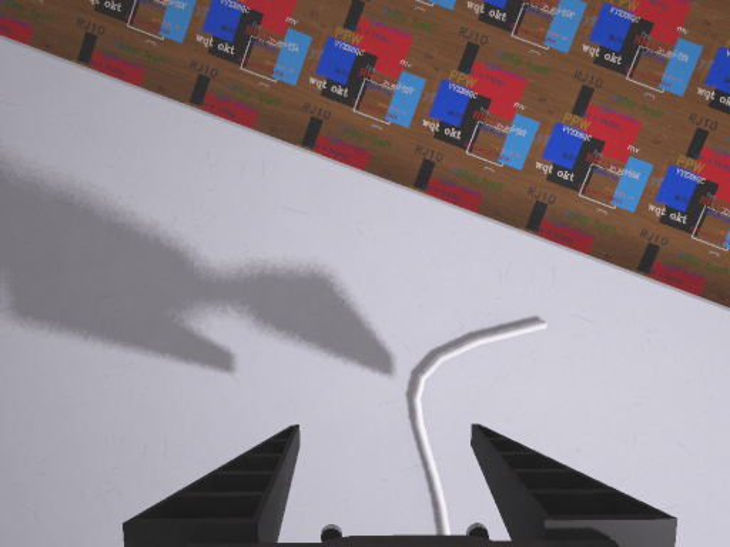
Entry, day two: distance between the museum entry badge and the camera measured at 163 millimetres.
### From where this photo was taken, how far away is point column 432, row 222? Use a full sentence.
Point column 432, row 222 is at a depth of 183 millimetres.

